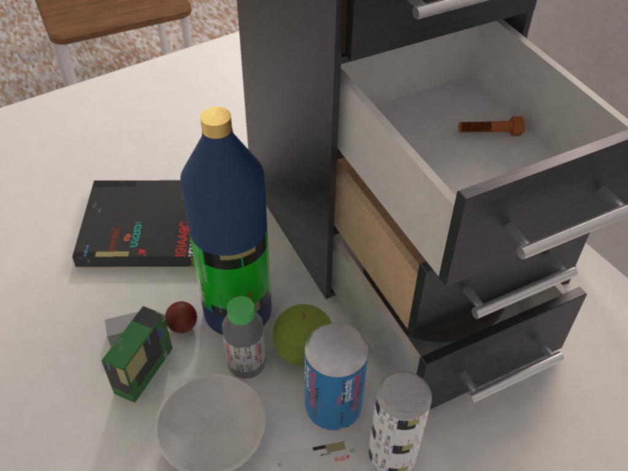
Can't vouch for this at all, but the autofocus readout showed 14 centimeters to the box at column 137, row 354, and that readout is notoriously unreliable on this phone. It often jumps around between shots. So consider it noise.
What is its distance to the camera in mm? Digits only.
794
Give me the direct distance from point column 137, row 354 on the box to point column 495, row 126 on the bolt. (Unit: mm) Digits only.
463
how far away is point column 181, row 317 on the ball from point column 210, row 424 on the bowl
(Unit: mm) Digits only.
136
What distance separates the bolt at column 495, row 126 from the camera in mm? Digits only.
763
